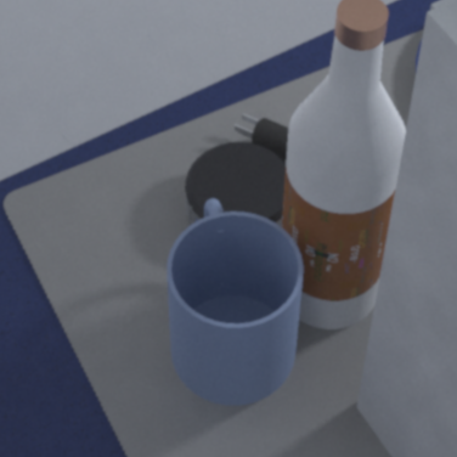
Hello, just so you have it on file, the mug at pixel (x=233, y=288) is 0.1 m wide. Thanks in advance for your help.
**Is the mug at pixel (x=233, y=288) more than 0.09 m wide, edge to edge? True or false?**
True

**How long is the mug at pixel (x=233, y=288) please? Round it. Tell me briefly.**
0.16 m end to end.

